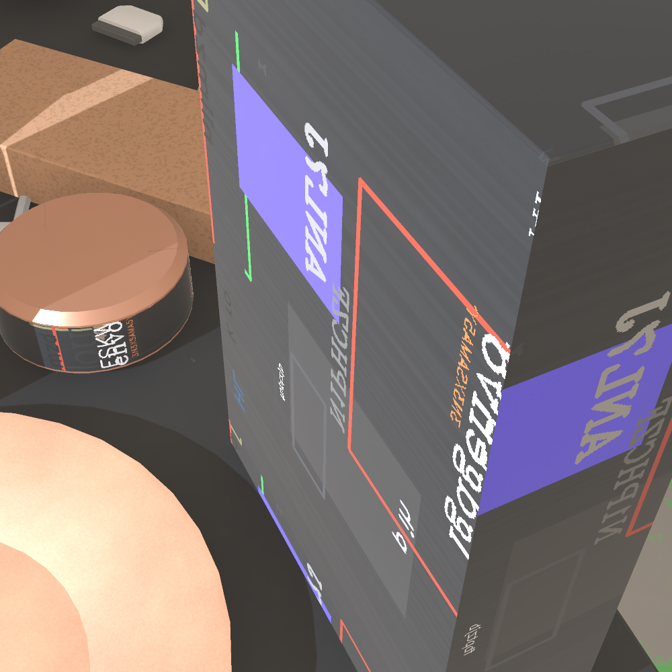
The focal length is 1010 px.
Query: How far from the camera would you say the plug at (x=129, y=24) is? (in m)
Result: Roughly 0.609 m
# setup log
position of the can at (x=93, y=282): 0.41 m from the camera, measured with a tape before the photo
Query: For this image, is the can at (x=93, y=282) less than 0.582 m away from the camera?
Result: Yes
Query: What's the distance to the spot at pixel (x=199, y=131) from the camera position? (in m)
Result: Roughly 0.496 m
